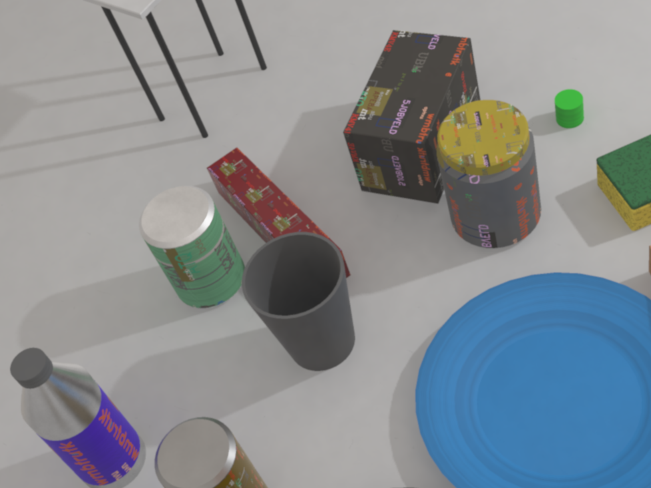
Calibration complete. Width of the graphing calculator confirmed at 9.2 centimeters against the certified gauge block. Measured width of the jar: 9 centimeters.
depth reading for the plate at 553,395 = 95 centimeters
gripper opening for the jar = 9 centimeters
